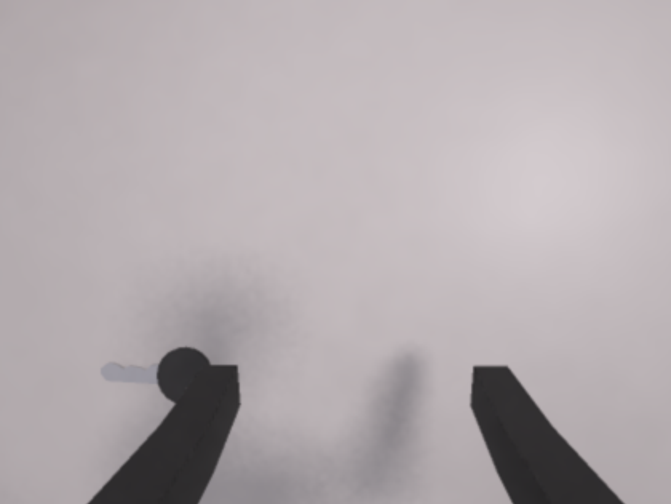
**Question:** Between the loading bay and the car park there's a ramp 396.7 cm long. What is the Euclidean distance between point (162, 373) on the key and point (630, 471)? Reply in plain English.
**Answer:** Around 20.2 cm.

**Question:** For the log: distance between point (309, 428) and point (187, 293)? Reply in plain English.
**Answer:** Around 8.1 cm.

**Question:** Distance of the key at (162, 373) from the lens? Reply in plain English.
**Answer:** 21.1 cm from the camera.

